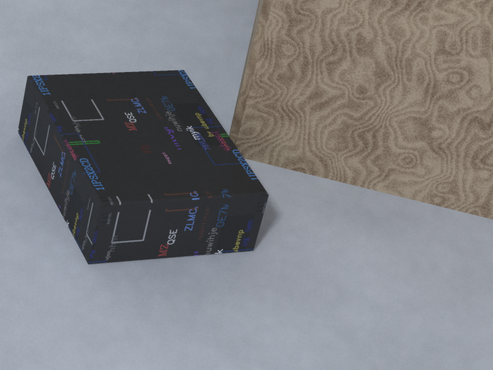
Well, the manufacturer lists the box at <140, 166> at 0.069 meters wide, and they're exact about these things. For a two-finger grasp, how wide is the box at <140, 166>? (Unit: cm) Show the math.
Physical size ≈ 6.9 cm, as given
Answer: 6.9 cm
